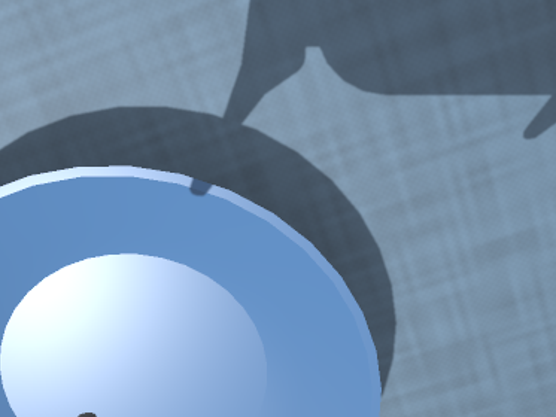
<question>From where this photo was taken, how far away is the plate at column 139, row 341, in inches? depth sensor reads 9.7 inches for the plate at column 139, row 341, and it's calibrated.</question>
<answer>9.7</answer>
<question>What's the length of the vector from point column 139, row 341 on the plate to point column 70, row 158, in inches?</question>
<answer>2.7</answer>
